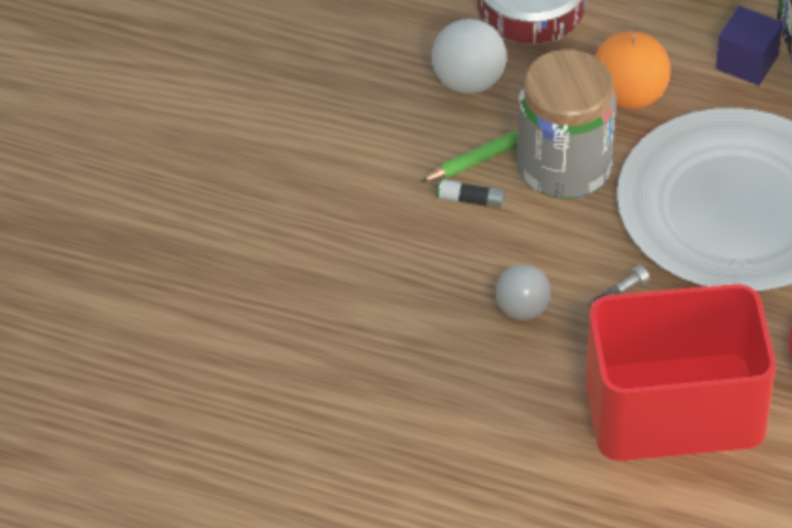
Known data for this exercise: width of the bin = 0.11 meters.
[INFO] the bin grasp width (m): 0.11
